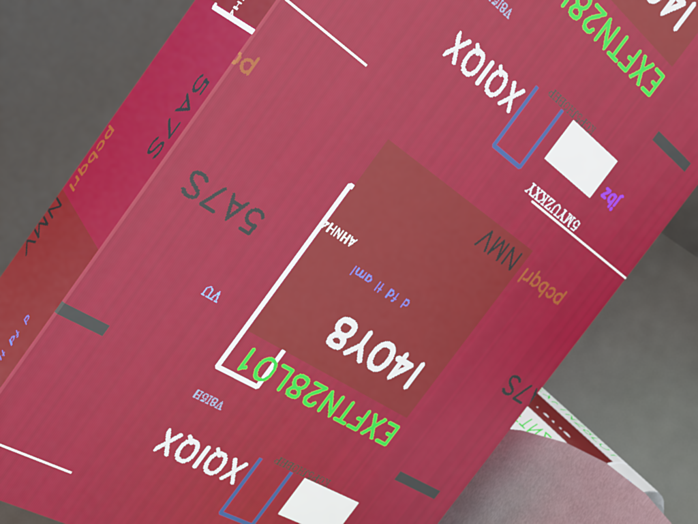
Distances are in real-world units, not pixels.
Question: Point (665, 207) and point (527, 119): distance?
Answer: approximately 85 millimetres

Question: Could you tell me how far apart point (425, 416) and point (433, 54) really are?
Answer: approximately 144 millimetres

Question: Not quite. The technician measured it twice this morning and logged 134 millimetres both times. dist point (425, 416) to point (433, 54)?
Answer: 134 millimetres

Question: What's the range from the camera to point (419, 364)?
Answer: approximately 369 millimetres

